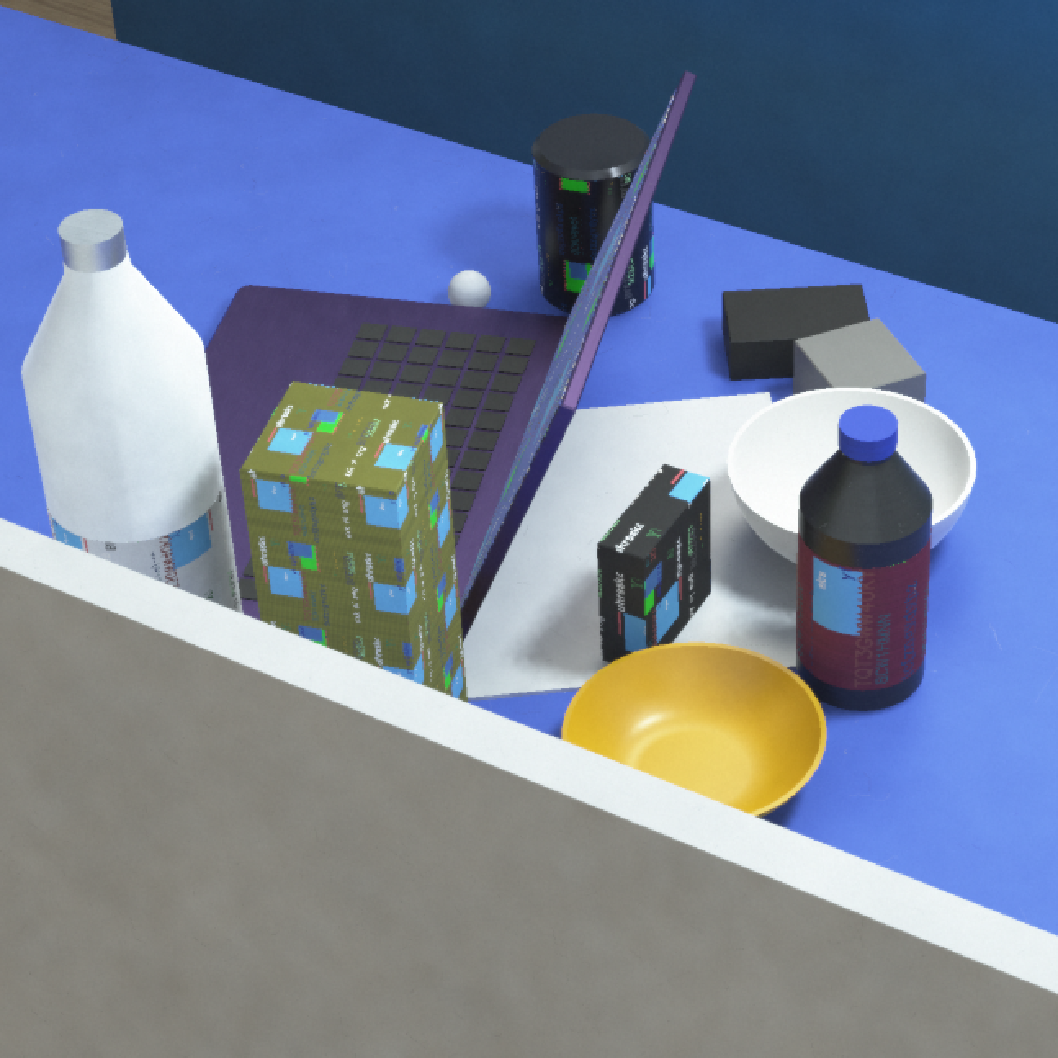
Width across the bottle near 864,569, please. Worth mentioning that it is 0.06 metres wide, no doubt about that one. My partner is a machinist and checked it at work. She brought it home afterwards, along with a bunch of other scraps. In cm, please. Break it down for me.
True size = 6.0 cm (as stated)
There's nothing to calculate: the width is 6.0 cm.
